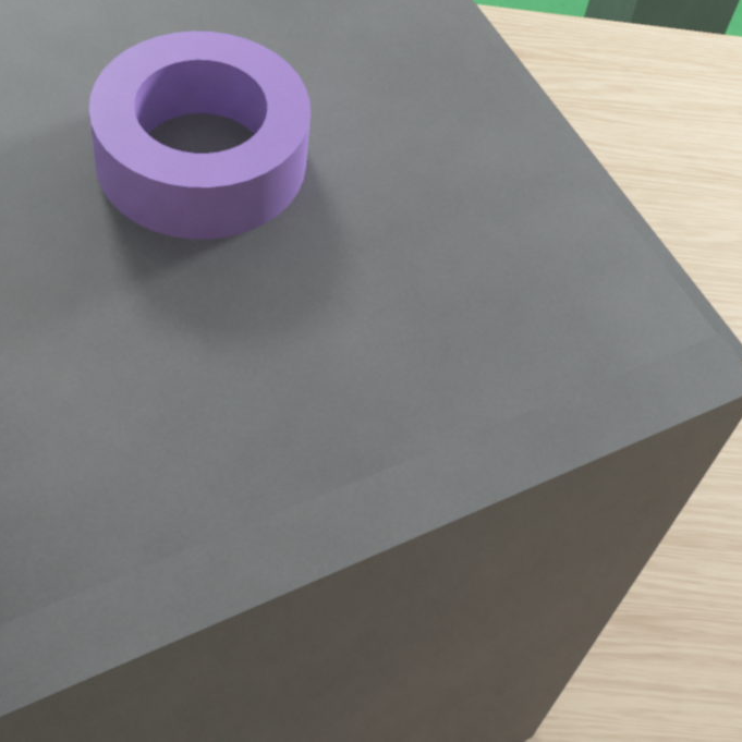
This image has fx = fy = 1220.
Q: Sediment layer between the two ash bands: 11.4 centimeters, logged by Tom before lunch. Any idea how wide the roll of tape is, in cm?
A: 5.1 centimeters or so.
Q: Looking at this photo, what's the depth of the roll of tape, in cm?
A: About 28.1 centimeters from the camera.
